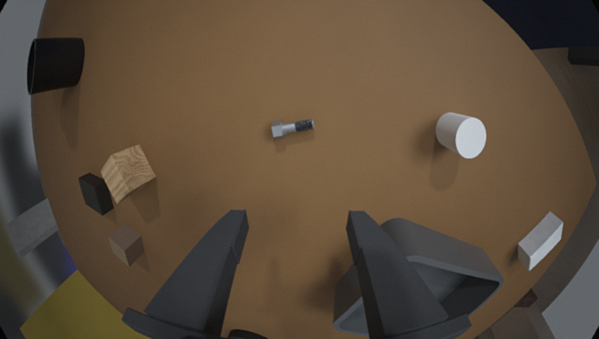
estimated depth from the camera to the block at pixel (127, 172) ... 15.6 cm.
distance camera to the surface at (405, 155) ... 14.4 cm.
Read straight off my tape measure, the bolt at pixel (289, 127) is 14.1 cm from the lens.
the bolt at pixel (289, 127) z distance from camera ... 14.1 cm.
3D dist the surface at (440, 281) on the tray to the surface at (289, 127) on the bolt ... 23.2 cm.
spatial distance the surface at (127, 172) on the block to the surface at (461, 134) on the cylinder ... 27.5 cm.
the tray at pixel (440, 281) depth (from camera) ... 17.8 cm.
